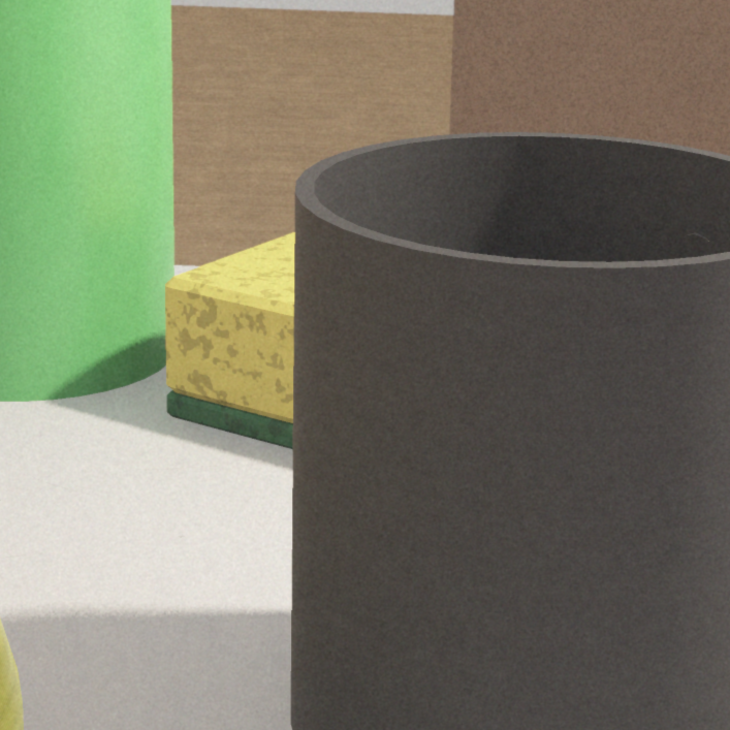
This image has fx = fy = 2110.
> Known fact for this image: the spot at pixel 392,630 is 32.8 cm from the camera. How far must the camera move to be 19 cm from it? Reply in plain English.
Going by the figure you gave, it's 13.8 cm.
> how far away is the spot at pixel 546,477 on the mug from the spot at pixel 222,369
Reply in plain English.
I get 19.4 cm.
